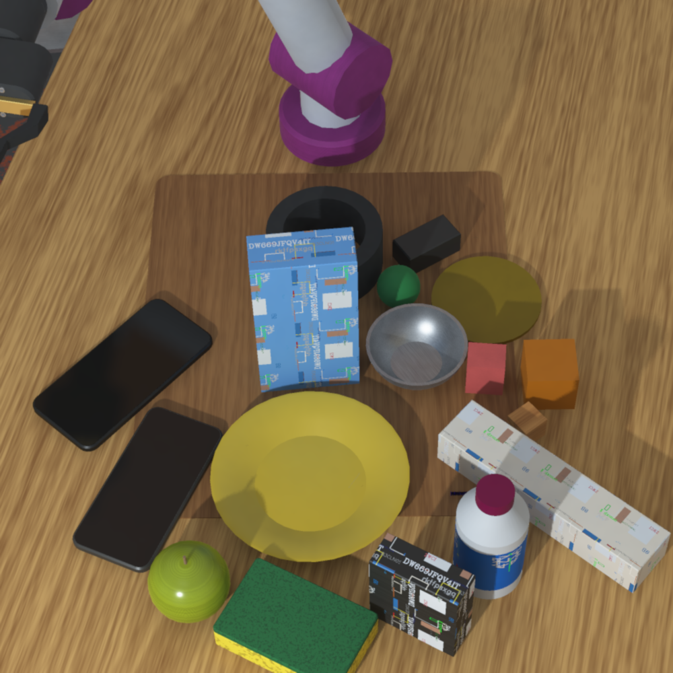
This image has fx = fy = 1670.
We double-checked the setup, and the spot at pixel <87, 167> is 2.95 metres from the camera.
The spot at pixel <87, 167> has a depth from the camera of 2.95 metres.
